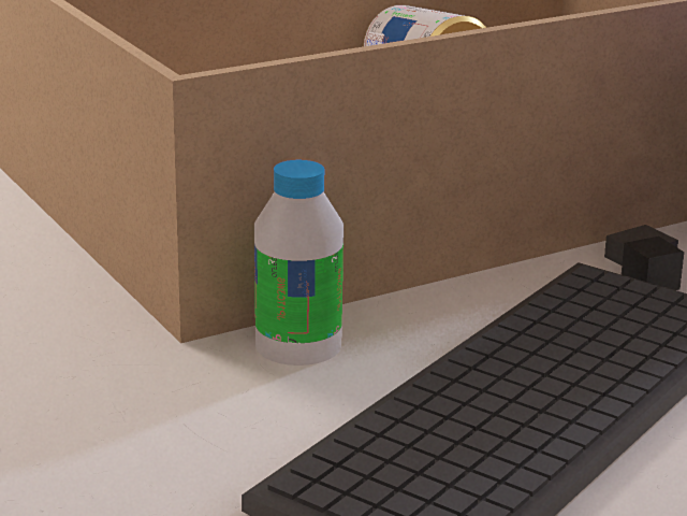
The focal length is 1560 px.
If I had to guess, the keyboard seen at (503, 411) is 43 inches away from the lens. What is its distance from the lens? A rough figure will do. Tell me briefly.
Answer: Depth: 34 inches.
